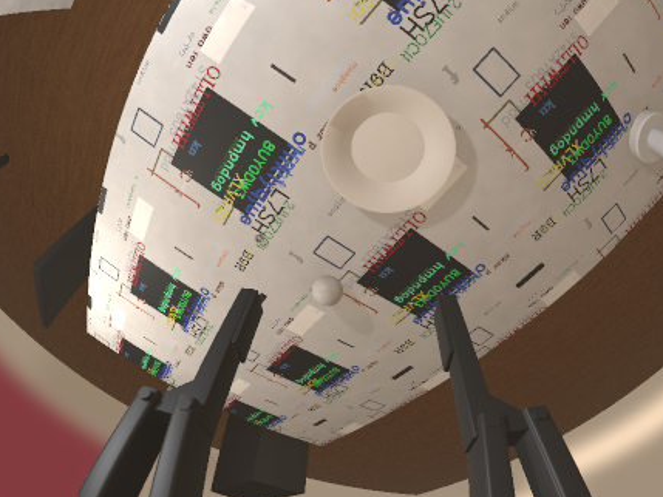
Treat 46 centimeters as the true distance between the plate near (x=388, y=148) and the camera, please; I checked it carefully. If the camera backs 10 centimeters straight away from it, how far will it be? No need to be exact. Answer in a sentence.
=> That would be 56 centimeters.
